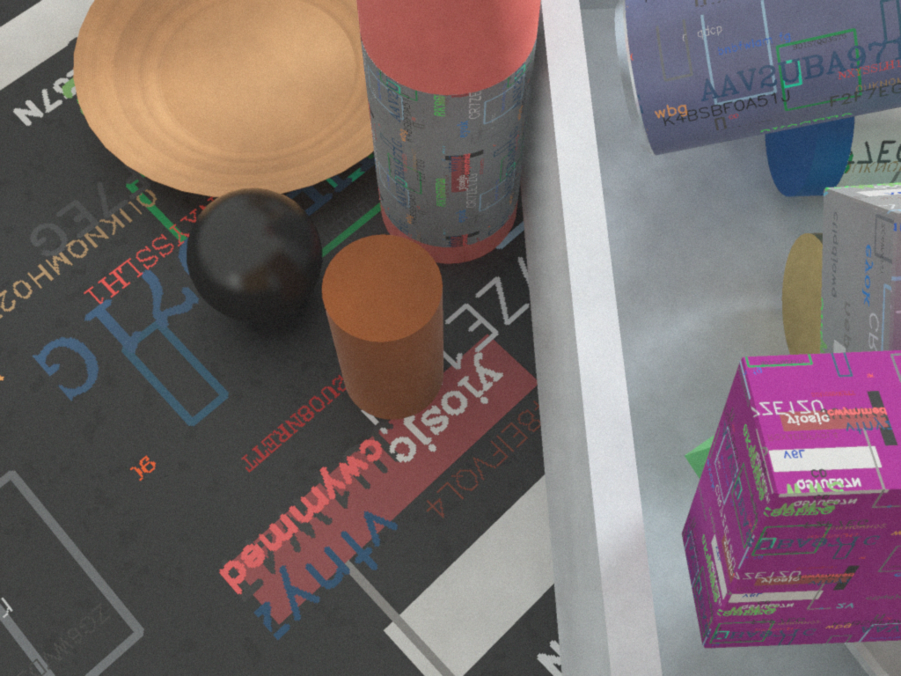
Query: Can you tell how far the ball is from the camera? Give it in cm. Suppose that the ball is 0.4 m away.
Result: 40 cm.
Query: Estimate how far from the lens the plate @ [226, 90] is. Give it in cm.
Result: 49.4 cm.
